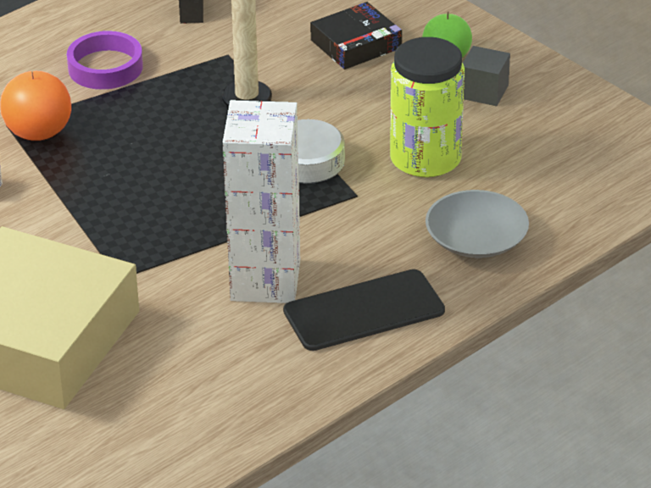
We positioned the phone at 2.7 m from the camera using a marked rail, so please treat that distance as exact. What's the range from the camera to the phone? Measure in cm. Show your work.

Depth: about 270.0 cm (as stated)
No estimate is needed, so the answer is 270.0 cm.
